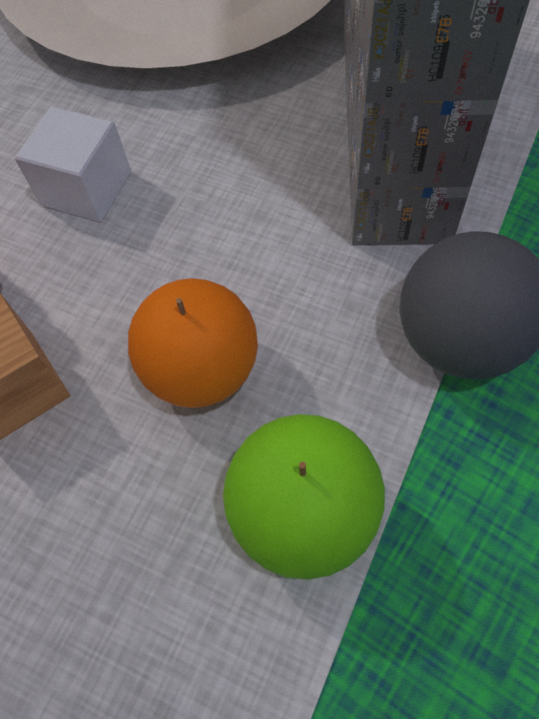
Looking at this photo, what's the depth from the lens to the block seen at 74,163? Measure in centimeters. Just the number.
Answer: 34.5
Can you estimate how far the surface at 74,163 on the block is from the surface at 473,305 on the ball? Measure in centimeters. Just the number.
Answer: 21.4
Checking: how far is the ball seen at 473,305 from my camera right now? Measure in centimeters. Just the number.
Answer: 27
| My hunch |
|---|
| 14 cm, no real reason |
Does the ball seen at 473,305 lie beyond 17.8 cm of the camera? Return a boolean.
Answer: True
